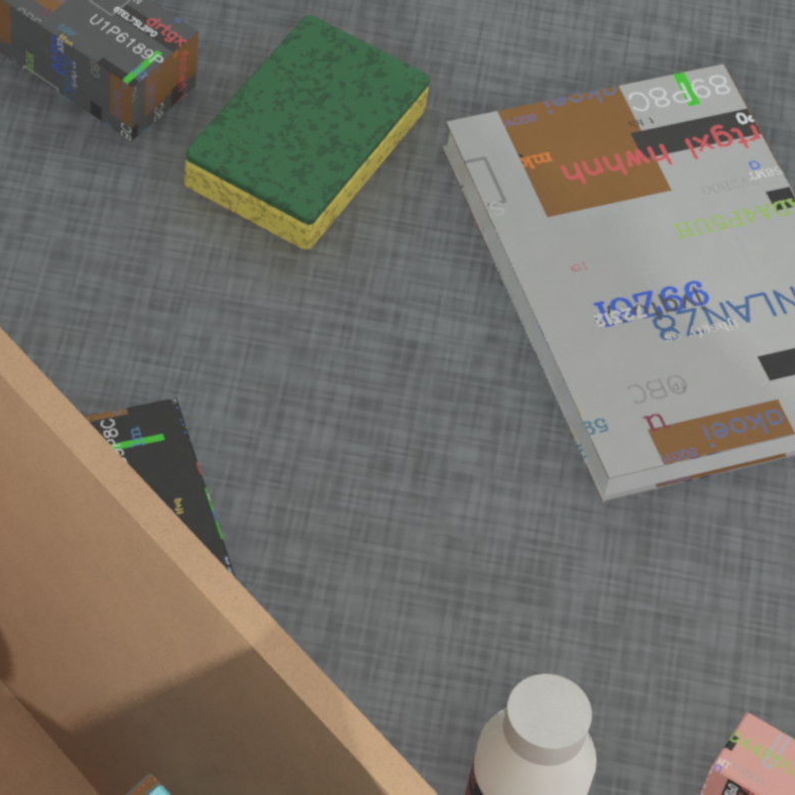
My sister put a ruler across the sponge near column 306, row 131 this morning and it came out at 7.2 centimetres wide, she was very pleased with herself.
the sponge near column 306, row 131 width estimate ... 7.2 centimetres
